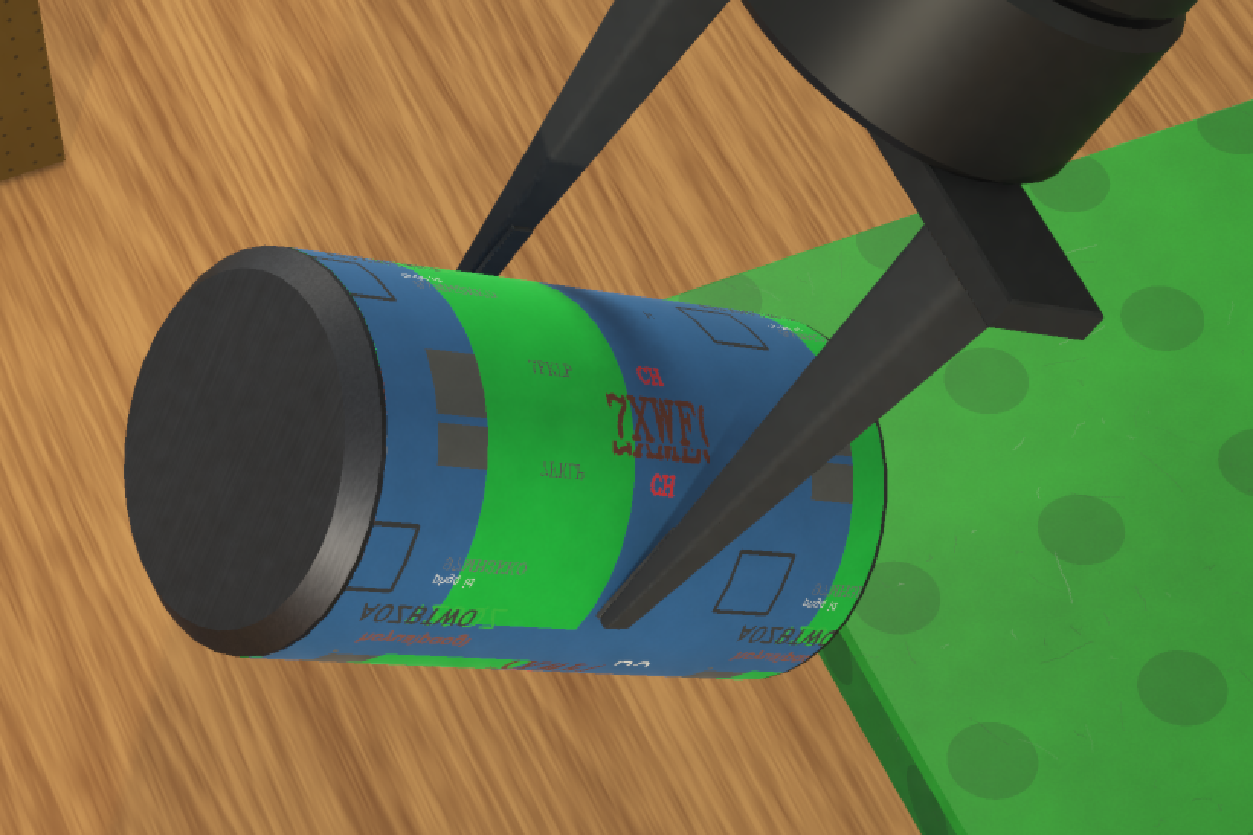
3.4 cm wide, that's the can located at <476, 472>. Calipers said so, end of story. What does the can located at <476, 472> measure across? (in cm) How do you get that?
Physical size ≈ 3.4 cm, as given
So the width is 3.4 cm.
